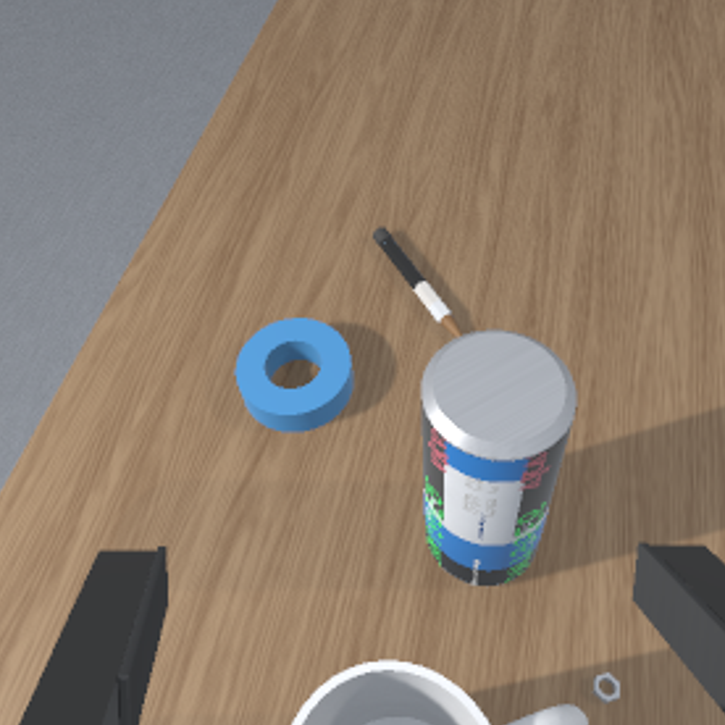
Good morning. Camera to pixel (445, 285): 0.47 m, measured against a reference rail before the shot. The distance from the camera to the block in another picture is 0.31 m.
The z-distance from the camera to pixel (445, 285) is 0.47 m.
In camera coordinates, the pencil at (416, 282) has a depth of 0.46 m.
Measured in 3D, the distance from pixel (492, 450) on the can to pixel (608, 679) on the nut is 0.145 m.
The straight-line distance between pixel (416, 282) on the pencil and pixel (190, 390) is 0.151 m.
